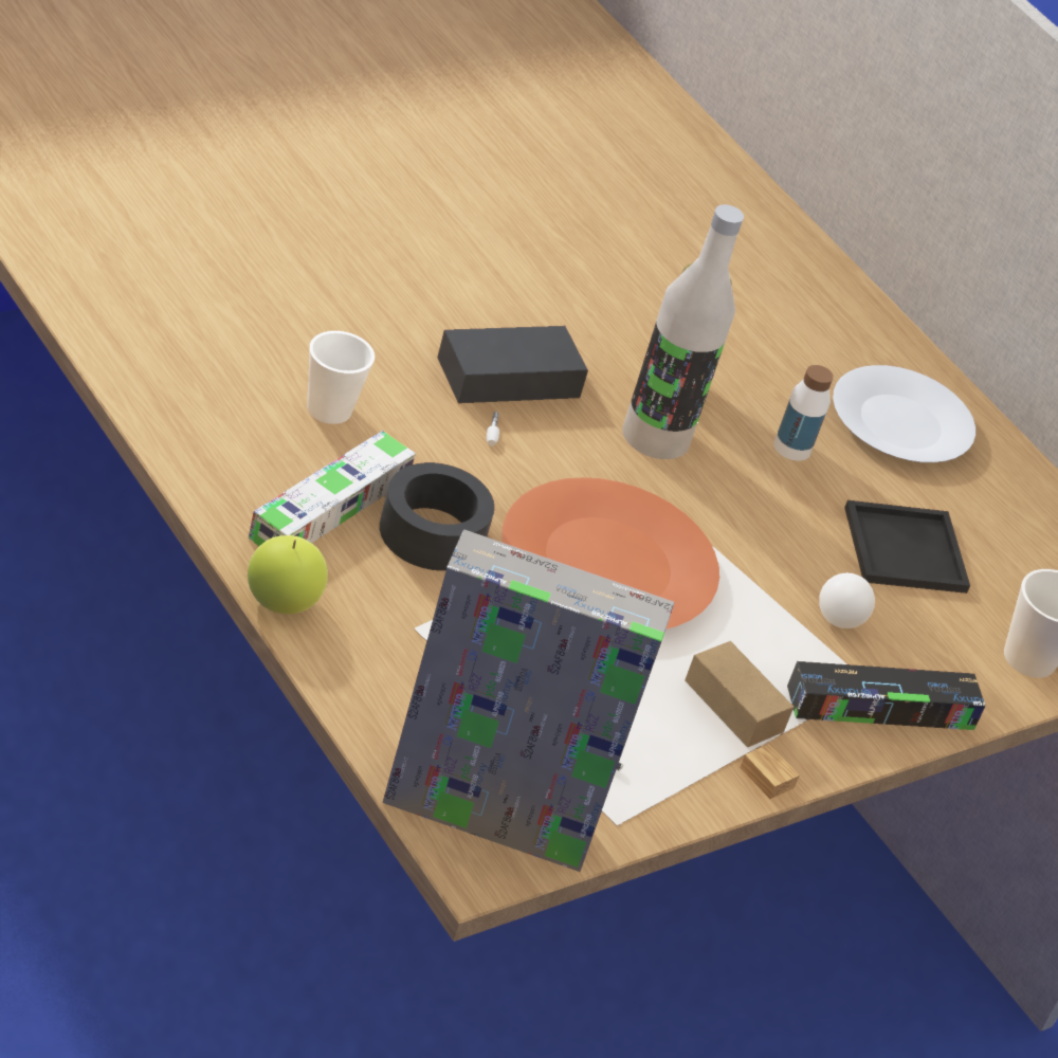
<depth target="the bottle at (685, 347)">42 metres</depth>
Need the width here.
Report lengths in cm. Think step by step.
42 metres can't be right, so I'll go by the picture.
Distance ≈ 285.1 cm
Edges: (657, 320), (723, 342)
Size in pixels = √((723 - 657)² + (342 - 320)²) = 70 px
Focal length ≈ 2730 px
Real size = distance · size in pixels / focal length = 285.1 · 70 / 2730 = 7.3 cm
